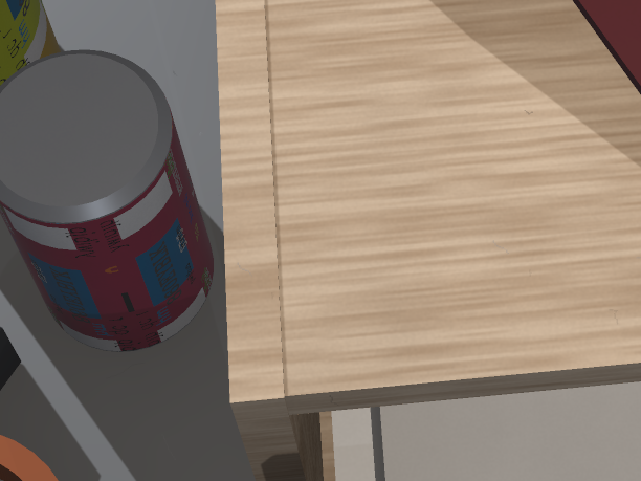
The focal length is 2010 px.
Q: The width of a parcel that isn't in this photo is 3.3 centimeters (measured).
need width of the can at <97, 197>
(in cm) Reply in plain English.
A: I'd estimate 6.5 centimeters.
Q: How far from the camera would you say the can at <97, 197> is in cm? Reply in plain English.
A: 66.1 centimeters or so.
